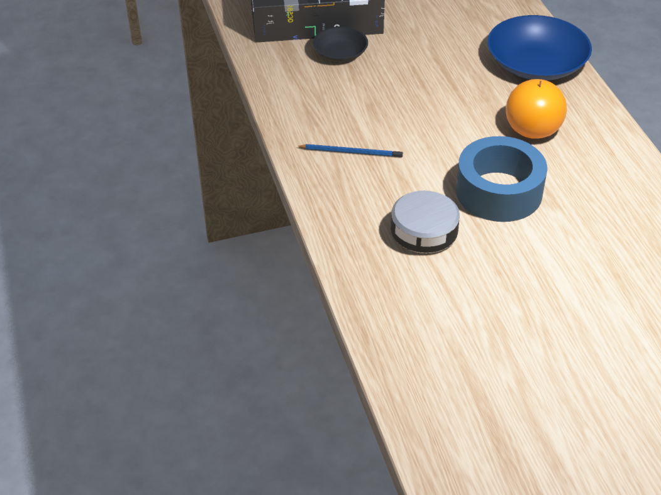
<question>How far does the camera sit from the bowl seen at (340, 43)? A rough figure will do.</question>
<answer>66in</answer>
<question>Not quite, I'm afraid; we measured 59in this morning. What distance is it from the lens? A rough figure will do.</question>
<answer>59in</answer>
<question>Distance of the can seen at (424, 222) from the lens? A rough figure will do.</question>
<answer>48in</answer>
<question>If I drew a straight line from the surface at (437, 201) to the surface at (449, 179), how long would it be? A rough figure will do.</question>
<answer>3in</answer>
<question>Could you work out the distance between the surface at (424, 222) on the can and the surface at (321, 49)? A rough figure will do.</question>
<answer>15in</answer>
